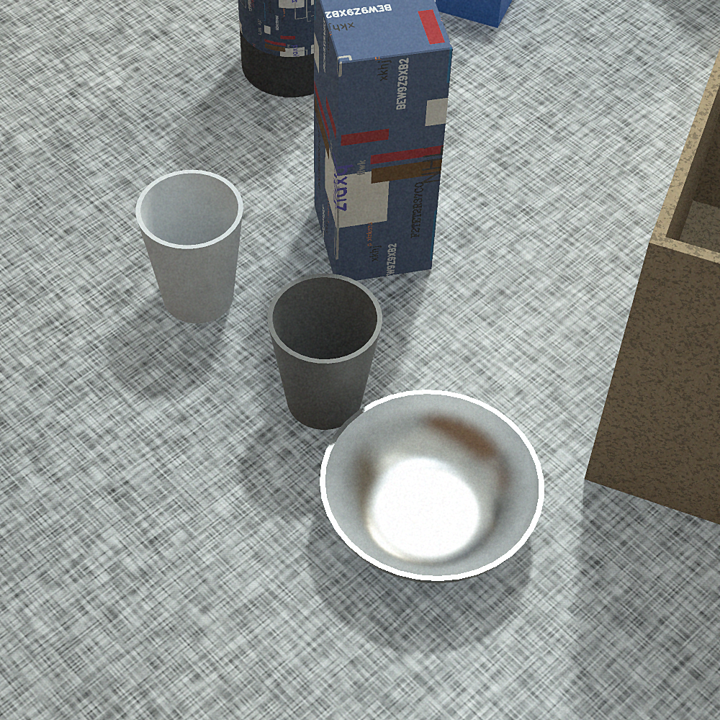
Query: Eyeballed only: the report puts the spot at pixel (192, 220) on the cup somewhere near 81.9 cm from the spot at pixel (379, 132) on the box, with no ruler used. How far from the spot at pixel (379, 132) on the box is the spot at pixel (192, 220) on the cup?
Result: Estimated: 15 cm.
